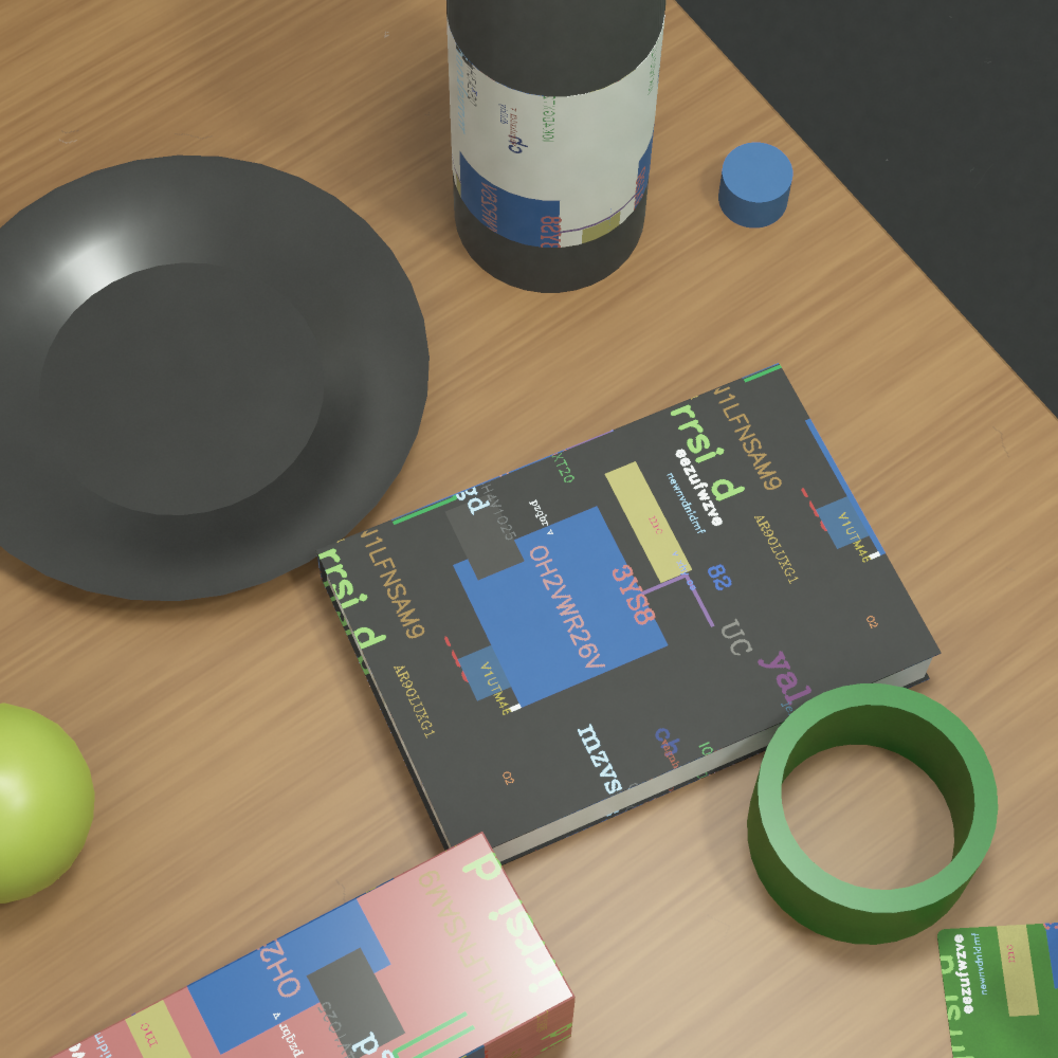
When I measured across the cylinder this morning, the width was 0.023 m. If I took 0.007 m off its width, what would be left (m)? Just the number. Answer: 0.016
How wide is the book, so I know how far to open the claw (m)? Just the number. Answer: 0.11
